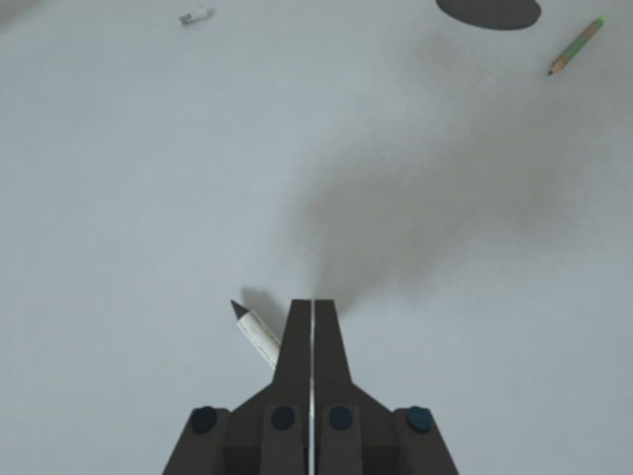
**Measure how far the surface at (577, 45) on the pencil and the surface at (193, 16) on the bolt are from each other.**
Roughly 0.316 metres in a straight line.

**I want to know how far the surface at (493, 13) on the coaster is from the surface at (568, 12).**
Just about 0.086 metres.

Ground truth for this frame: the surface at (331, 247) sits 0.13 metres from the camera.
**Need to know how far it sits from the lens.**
0.13 metres.

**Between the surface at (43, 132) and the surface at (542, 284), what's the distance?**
Straight line: 0.286 metres.

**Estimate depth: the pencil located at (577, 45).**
0.216 metres.

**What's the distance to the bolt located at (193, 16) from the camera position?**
The camera is 0.225 metres from the bolt located at (193, 16).

